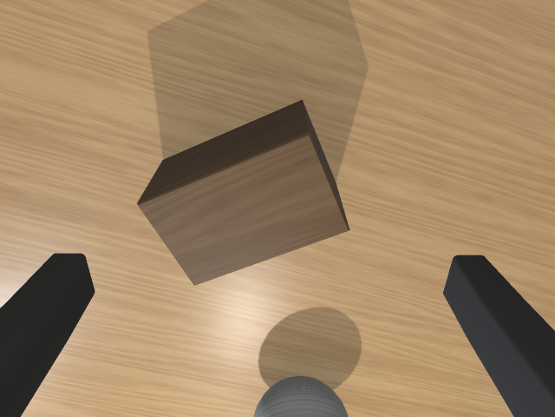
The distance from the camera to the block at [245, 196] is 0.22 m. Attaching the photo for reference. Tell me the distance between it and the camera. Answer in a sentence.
That's 0.22 m.
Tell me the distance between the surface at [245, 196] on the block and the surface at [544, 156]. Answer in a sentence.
It comes to 0.209 m.
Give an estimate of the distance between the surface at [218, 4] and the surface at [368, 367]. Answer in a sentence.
I get 0.33 m.
